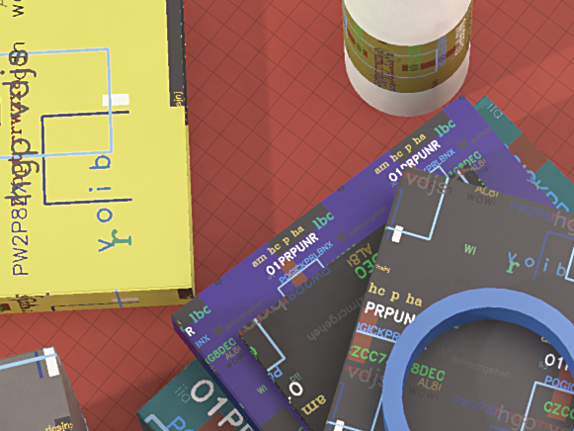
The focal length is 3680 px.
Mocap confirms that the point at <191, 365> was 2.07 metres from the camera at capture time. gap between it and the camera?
2.07 metres.
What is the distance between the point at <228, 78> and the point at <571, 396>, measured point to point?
~0.35 metres.
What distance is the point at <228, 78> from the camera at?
~2.2 metres.
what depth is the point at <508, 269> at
~1.99 metres.
